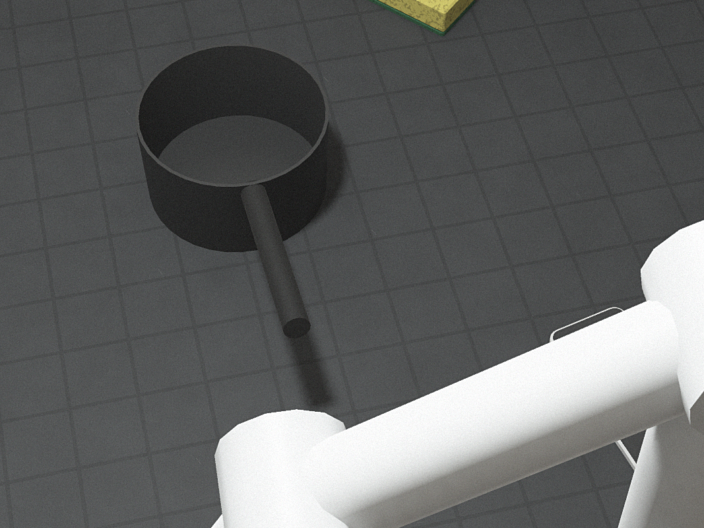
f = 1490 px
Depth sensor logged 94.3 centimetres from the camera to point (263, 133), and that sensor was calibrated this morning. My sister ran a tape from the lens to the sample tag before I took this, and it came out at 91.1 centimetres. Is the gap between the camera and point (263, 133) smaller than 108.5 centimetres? Yes.
